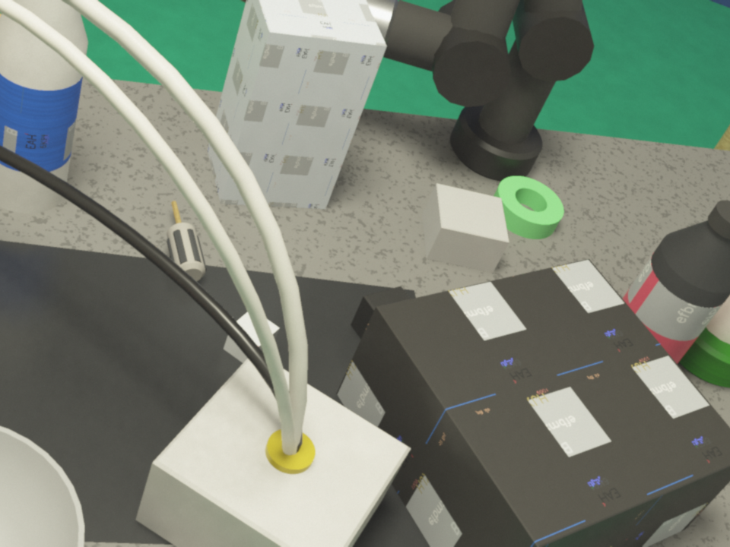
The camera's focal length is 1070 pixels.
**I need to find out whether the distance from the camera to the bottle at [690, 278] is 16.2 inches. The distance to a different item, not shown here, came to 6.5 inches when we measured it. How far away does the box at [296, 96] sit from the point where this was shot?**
32 inches.

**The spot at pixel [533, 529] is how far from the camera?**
Its depth is about 24.2 inches.

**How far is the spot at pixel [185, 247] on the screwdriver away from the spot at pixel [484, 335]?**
It comes to 9.3 inches.

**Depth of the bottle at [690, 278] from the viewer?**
Around 31.3 inches.

